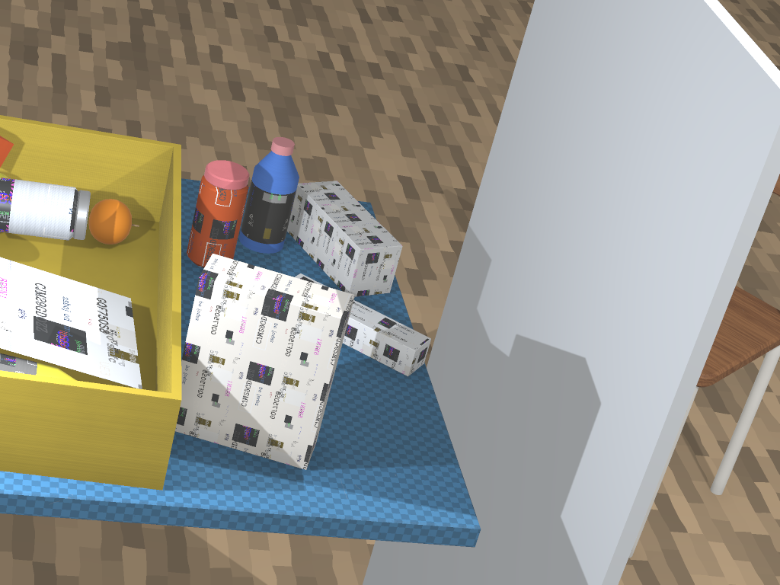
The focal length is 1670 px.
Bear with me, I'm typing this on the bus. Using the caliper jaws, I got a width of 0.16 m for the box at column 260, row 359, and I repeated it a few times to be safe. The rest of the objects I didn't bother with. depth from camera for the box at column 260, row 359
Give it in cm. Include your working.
Physical size = 16.0 cm (given)
Edge pixels: (185, 342), (331, 380)
Apparent size = √((331 - 185)² + (380 - 342)²) = 151 px
Depth = focal length × physical size / apparent size = 1670 × 16.0 / 151 = 177.0 cm
